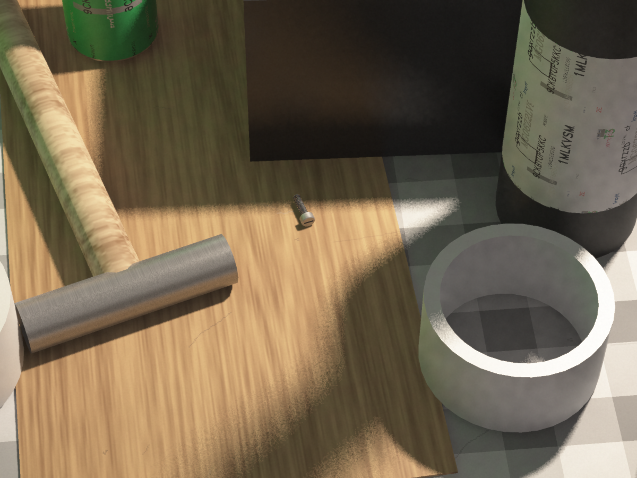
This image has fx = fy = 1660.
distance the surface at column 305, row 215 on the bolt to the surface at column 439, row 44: 11.5 cm
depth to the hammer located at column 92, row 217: 85.1 cm
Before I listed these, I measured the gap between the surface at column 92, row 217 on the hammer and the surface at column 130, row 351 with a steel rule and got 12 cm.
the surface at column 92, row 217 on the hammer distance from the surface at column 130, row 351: 12 cm
